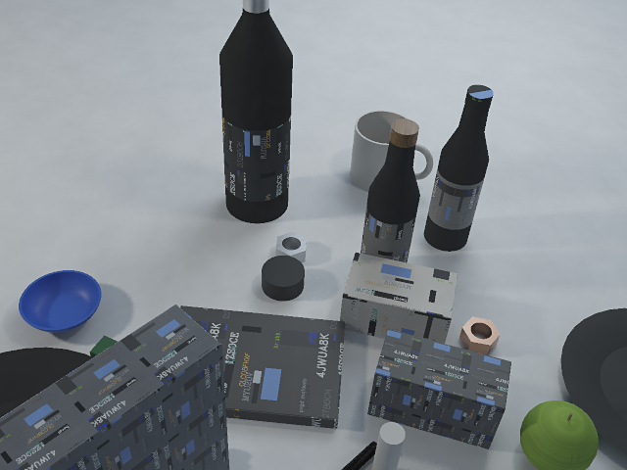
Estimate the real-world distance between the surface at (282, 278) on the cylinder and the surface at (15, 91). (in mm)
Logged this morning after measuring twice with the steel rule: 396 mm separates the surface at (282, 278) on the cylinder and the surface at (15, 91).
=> 396 millimetres
